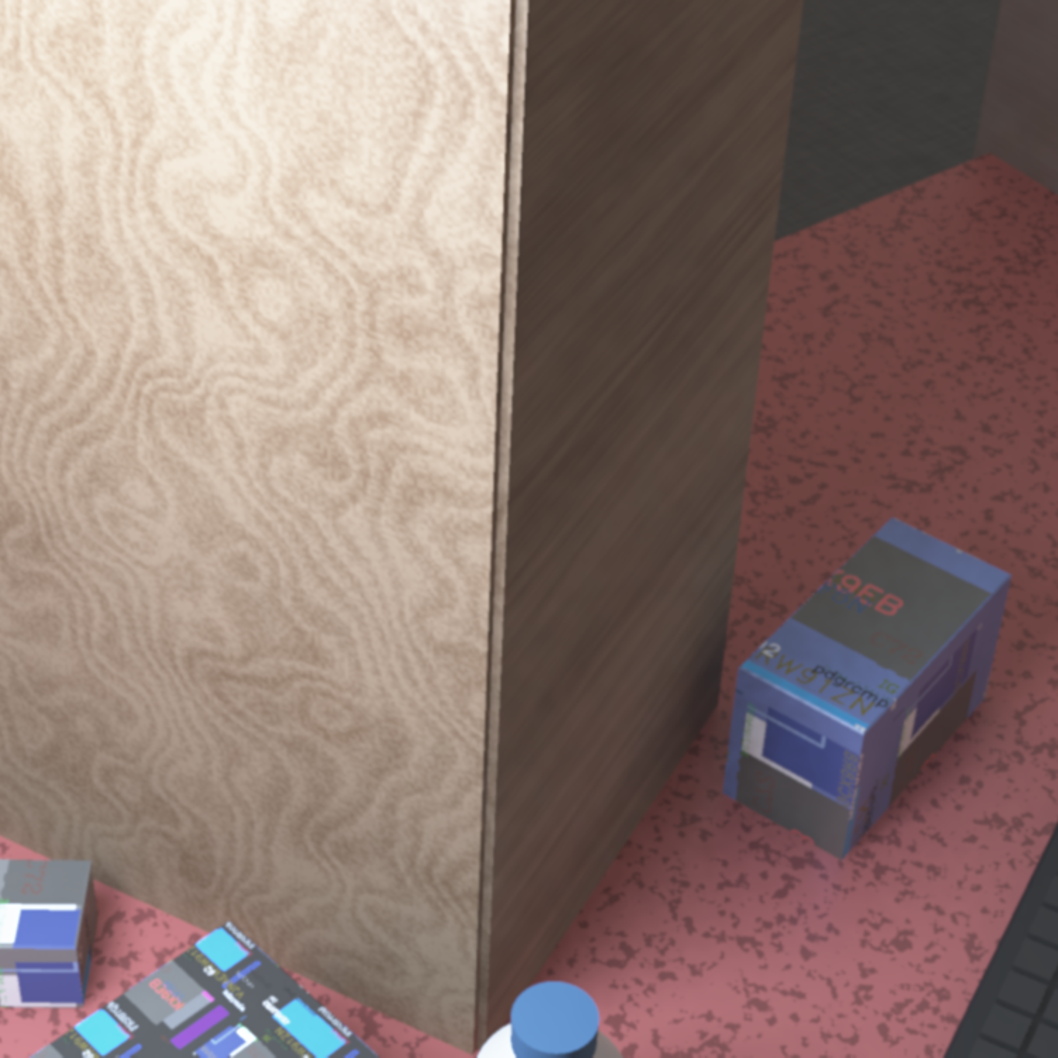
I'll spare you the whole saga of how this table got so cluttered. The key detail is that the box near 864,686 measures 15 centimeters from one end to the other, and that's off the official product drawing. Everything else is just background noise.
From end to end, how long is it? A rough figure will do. 15 centimeters end to end.
